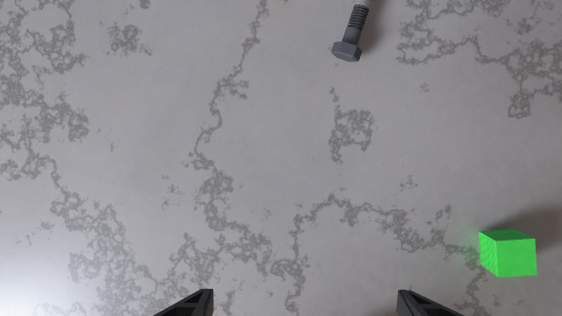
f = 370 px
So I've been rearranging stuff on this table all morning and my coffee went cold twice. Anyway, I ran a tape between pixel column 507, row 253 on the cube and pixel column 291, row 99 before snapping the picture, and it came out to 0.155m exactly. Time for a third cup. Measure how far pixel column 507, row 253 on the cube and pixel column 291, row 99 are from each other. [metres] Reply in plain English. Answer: It's 0.155m, as stated.
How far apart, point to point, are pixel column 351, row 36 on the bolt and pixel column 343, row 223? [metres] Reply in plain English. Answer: 0.115m
